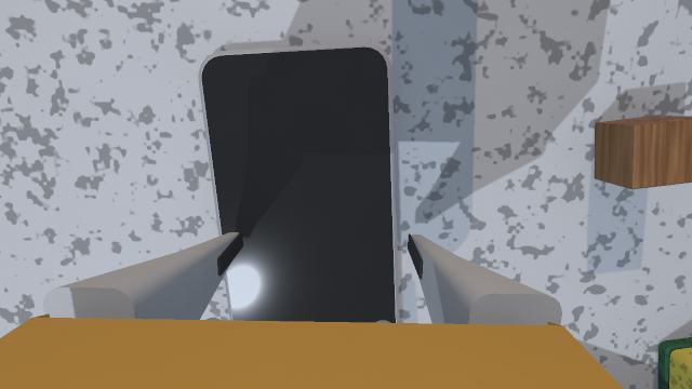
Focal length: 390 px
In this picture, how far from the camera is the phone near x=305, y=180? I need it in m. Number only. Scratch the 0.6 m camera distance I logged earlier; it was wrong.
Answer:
0.164
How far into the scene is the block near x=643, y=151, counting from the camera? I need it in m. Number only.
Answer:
0.145
